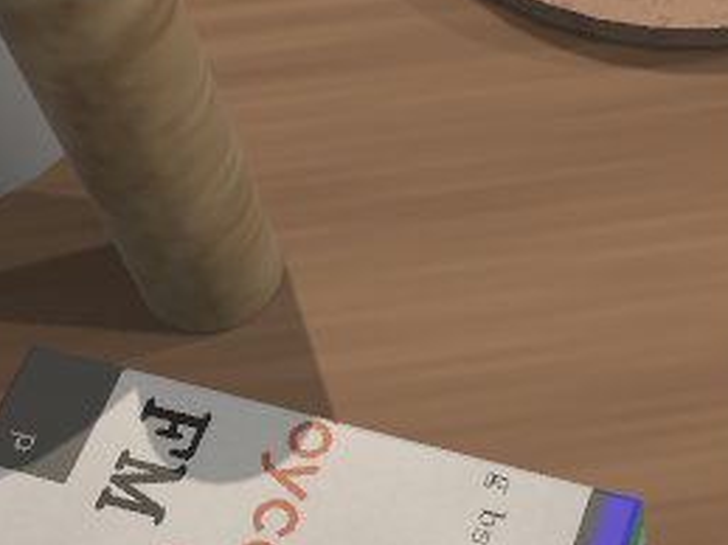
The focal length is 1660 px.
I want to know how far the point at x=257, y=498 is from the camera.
19 cm.
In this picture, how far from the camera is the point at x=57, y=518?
19.2 cm.
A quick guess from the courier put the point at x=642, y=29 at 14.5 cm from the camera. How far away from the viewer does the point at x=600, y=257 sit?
22.8 cm.
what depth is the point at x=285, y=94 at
25.1 cm.
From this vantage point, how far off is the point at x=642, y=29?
24.2 cm.
